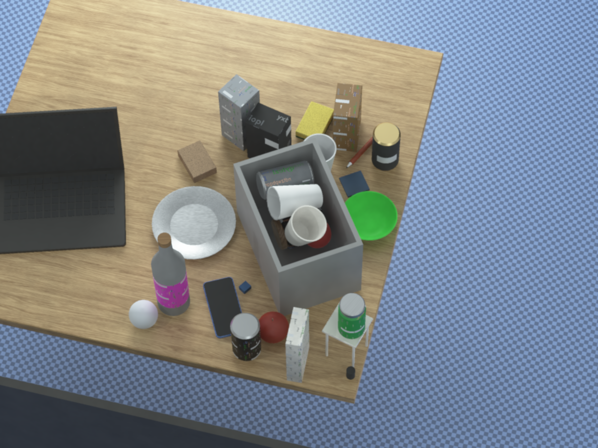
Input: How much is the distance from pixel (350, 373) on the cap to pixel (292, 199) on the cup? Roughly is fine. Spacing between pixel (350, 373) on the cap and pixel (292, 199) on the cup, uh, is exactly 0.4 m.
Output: 0.4 m
